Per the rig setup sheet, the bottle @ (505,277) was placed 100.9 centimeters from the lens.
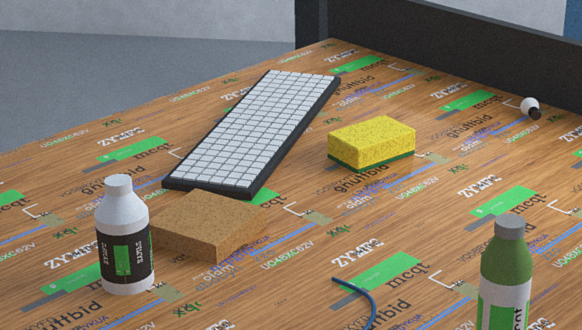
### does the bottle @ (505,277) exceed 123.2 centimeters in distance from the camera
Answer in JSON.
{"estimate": false}

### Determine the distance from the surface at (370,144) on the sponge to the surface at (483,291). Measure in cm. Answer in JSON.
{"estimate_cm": 43.1}

